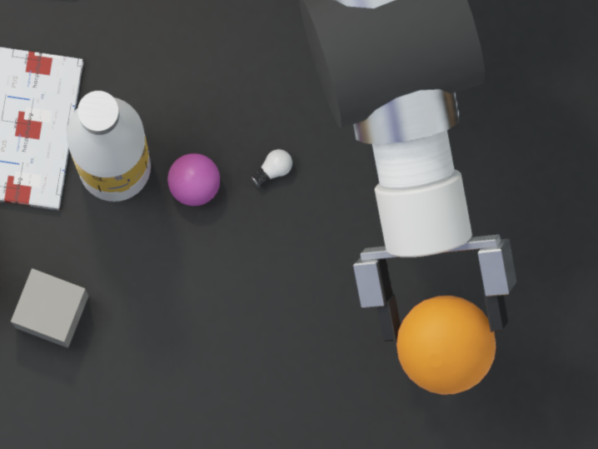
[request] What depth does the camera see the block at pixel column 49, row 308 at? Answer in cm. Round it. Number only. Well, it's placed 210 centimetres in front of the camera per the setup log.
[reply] 210
